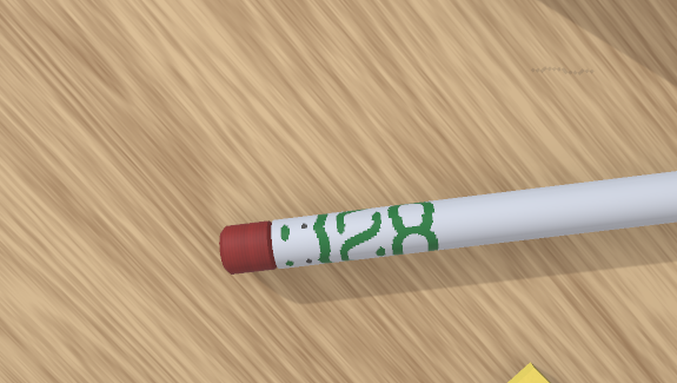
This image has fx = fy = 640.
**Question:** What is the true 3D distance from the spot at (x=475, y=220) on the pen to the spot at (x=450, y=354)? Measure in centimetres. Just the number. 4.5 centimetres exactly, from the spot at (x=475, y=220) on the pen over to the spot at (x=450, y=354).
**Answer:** 4.5

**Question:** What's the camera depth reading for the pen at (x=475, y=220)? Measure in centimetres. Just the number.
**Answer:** 16.9

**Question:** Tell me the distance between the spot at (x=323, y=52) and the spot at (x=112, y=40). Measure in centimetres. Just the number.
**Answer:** 5.9

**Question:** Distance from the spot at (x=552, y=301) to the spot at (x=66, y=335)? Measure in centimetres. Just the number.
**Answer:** 14.6

